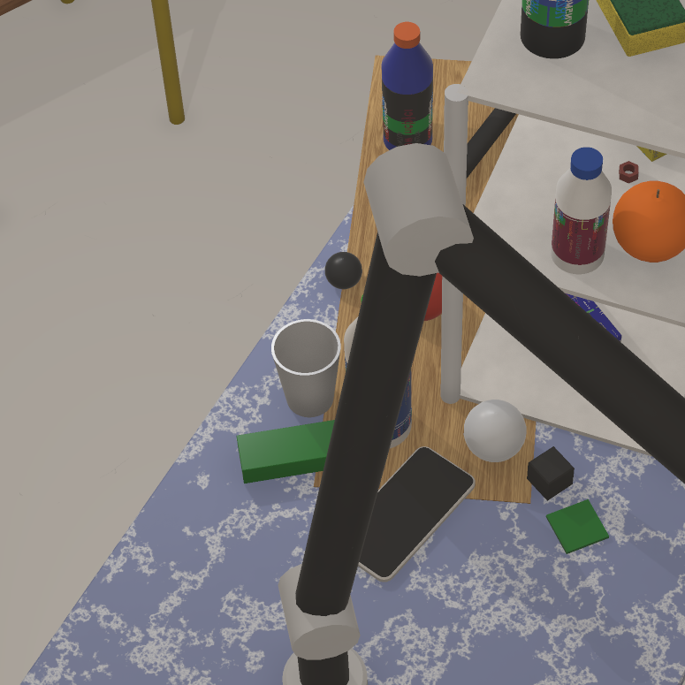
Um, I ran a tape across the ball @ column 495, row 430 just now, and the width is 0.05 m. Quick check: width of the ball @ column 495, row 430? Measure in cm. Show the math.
Real span = 5.0 cm (your figure)
There's nothing to calculate: the width is 5.0 cm.
